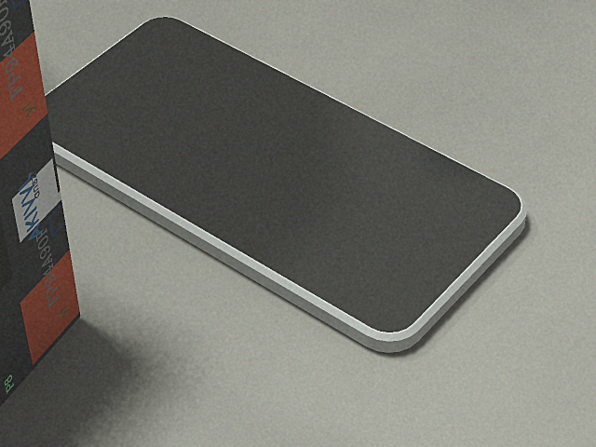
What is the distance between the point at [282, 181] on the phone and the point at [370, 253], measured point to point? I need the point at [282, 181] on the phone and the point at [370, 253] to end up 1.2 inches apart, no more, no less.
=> 1.6 inches
